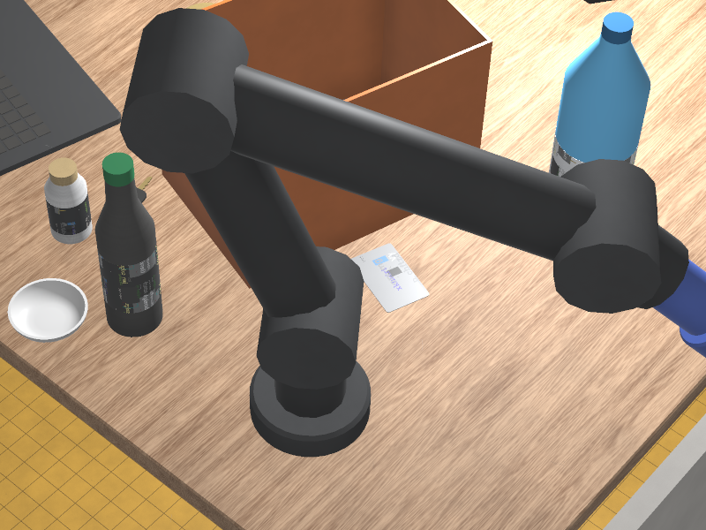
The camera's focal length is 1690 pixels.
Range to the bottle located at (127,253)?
about 1.69 metres
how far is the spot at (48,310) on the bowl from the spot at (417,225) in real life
about 0.42 metres
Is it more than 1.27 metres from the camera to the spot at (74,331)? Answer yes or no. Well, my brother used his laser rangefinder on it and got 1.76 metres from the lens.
yes
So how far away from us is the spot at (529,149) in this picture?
about 1.98 metres
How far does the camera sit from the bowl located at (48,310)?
about 1.8 metres
